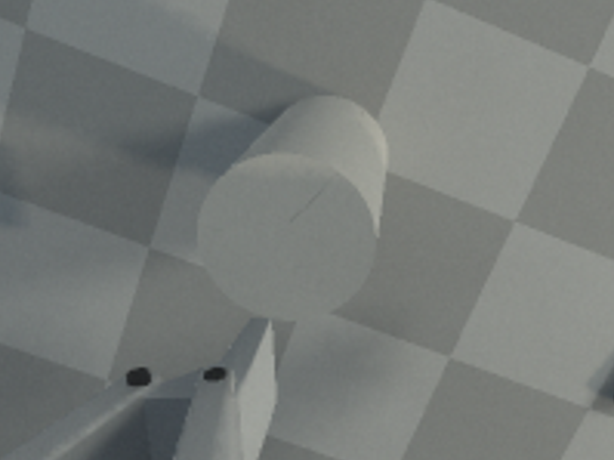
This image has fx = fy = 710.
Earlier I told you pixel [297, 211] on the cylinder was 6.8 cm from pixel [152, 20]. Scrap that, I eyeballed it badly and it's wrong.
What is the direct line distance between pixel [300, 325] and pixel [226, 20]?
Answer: 9.4 cm
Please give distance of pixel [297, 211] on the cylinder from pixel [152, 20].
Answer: 9 cm
